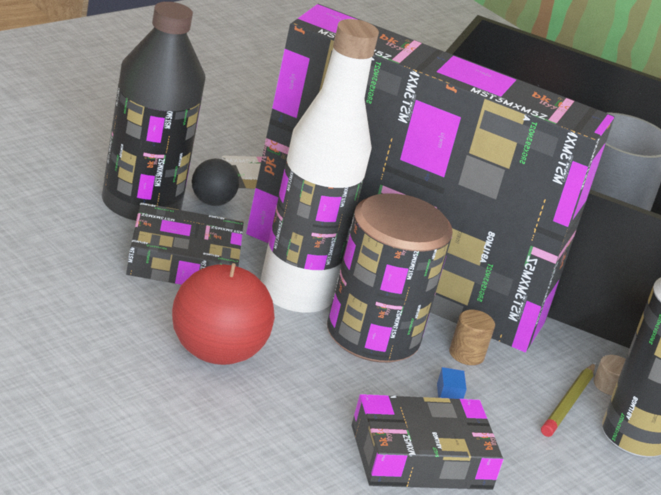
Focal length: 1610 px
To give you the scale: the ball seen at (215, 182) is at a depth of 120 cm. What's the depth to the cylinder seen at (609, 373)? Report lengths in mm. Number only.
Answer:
1113
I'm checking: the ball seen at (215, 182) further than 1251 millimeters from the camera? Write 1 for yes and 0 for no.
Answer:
0
